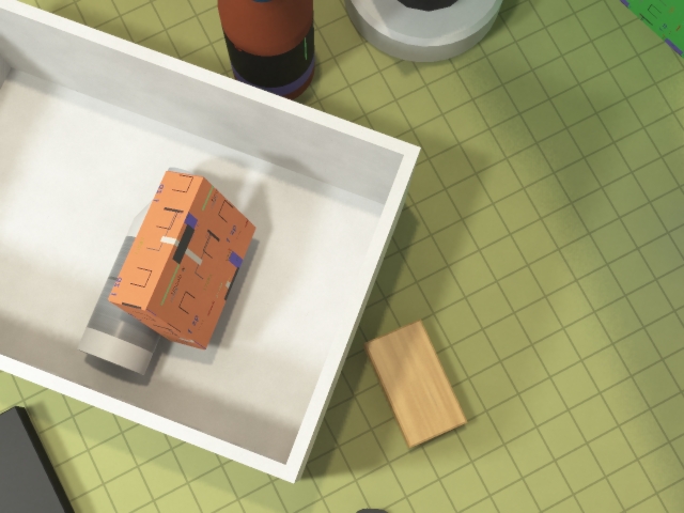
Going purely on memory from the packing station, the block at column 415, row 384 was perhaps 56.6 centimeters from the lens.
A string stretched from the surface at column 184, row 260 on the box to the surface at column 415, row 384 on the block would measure 16.9 centimeters.
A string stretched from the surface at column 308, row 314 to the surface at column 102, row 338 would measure 13.6 centimeters.
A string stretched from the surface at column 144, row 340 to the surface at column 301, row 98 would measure 20.5 centimeters.
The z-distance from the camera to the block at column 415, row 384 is 63.5 centimeters.
